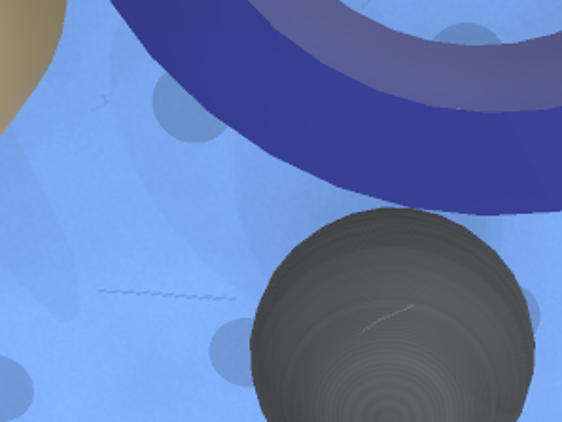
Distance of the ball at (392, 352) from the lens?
Maybe 137 millimeters.
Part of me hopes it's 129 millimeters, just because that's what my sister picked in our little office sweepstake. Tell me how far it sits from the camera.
Somewhere near 137 millimeters.
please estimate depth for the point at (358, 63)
That's 129 millimeters.
